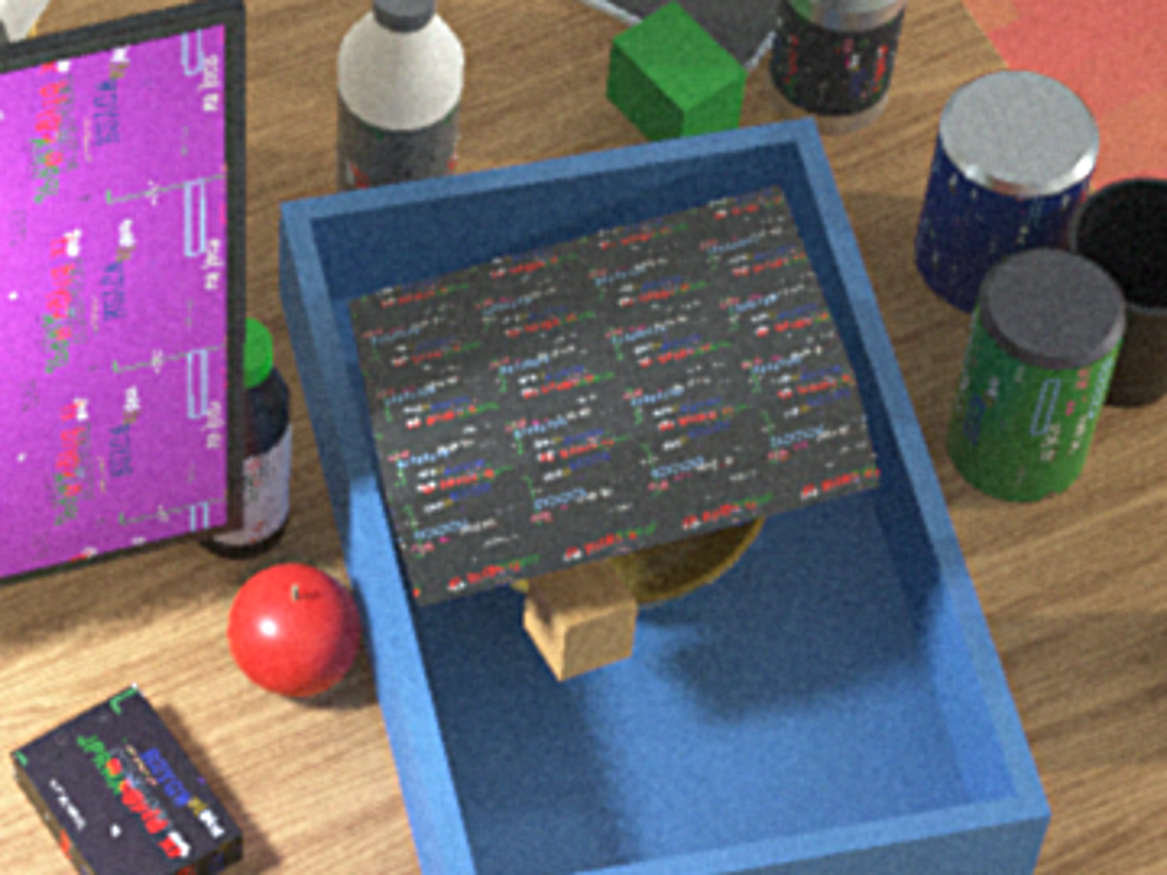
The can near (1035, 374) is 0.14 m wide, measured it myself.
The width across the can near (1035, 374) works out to 0.14 m.
